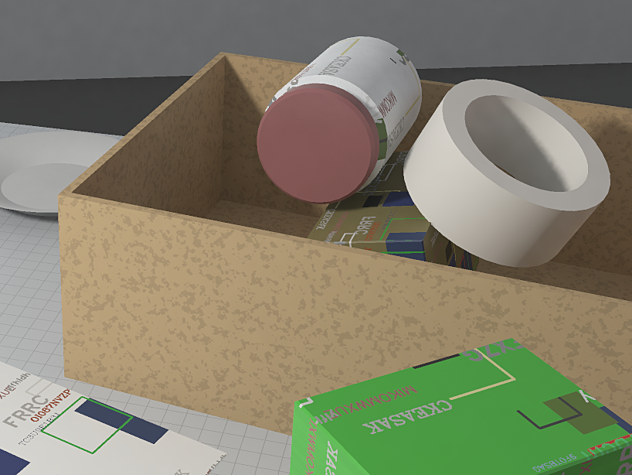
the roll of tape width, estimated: 0.1 m
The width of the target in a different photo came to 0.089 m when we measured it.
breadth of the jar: 0.073 m
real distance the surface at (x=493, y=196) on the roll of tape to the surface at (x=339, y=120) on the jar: 0.096 m
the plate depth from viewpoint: 0.938 m
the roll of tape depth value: 0.616 m
